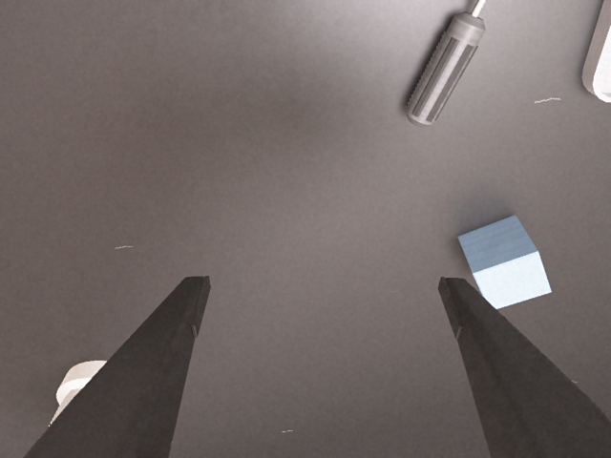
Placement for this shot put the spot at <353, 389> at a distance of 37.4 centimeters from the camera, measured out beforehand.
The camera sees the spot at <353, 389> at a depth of 37.4 centimeters.
